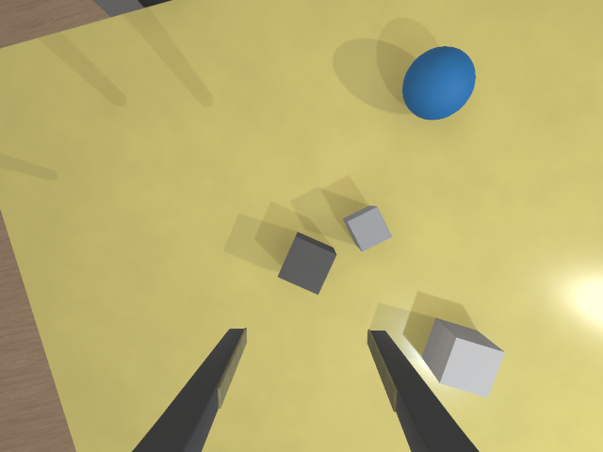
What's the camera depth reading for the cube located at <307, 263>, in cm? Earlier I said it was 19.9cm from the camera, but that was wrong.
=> 26.1 centimetres.
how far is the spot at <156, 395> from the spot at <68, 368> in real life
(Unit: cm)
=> 10 centimetres.
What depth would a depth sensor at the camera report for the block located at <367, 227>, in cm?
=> 25.9 centimetres.
